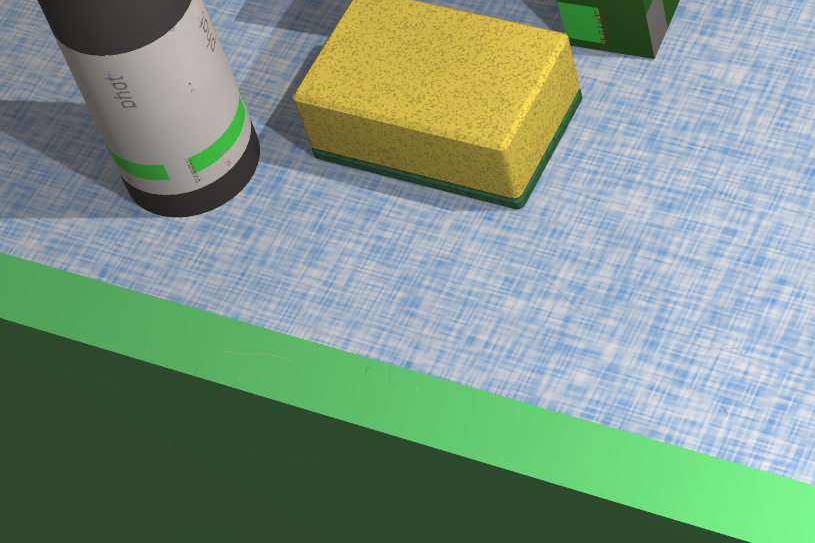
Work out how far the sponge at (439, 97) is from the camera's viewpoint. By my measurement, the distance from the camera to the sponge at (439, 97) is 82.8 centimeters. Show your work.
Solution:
Distance from the camera ≈ 82.8 cm (from the question)
So the depth is 82.8 cm.
